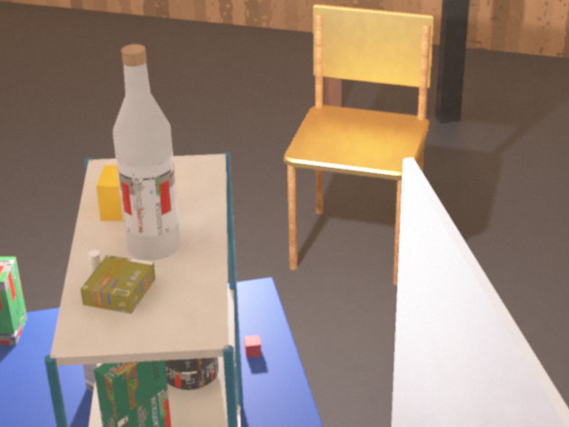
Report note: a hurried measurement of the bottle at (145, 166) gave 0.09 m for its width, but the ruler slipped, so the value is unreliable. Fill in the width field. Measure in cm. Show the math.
Depth ≈ 143.5 cm
Edges: (115, 154), (172, 149)
Size in pixels = sqrt((172 - 115)^2 + (154 - 149)^2) = 57 px
Focal length ≈ 1080 px
True size = depth * size in pixels / focal length = 143.5 * 57 / 1080 = 7.6 cm
